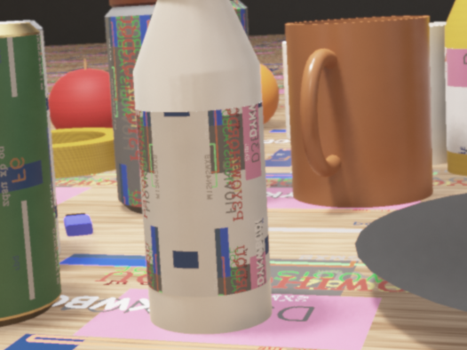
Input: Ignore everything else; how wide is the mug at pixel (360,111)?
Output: around 8.5 centimetres
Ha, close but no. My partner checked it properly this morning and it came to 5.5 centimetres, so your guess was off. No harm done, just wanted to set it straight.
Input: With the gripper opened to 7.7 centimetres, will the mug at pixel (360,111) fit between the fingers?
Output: yes
